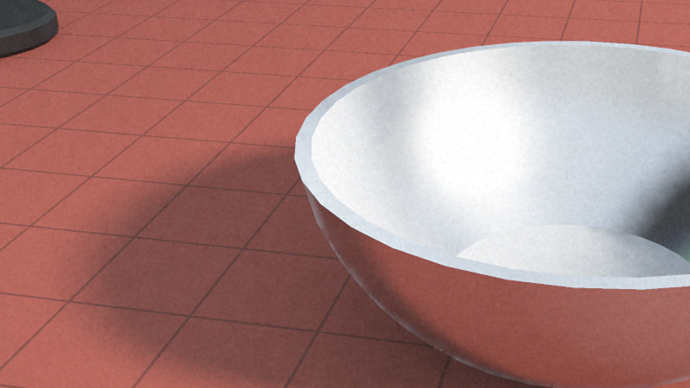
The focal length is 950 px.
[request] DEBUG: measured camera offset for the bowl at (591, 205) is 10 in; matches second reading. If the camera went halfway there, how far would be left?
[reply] 5 in
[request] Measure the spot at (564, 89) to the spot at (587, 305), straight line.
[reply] 4.7 in
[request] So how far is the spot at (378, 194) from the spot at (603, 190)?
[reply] 2.5 in
